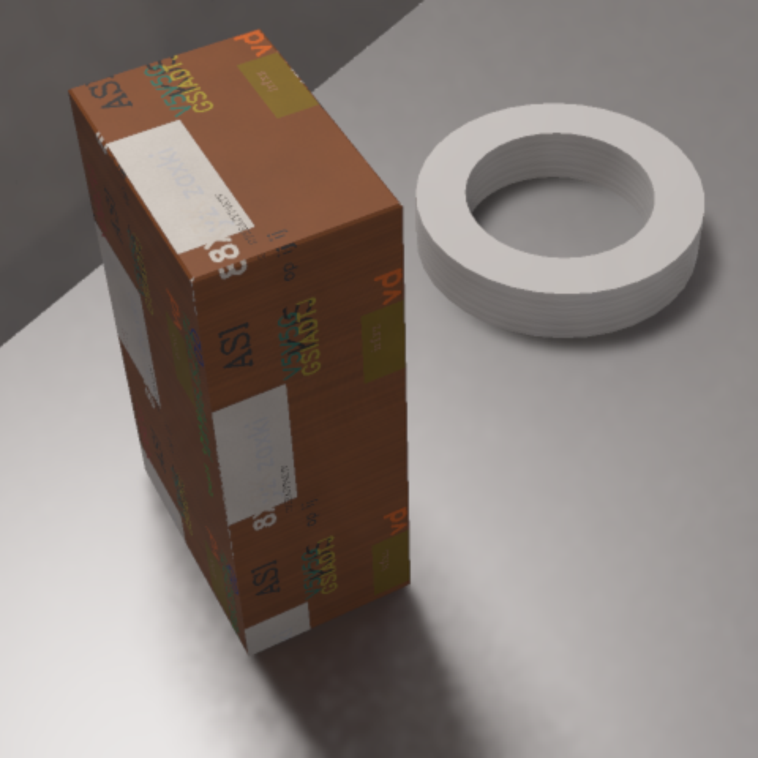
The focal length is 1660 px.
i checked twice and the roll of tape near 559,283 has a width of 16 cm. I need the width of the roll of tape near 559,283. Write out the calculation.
Real span ≈ 16.0 cm (from the question)
No estimate is needed, so the answer is 16.0 cm.
